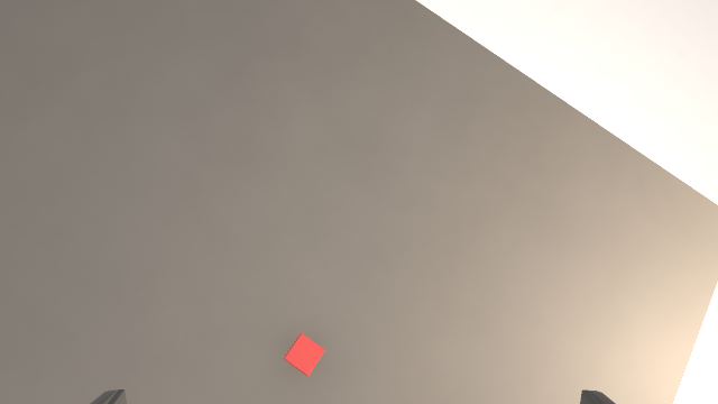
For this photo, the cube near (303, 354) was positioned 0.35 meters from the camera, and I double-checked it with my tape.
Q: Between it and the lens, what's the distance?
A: 0.35 meters
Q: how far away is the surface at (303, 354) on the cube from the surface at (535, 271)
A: 0.226 meters
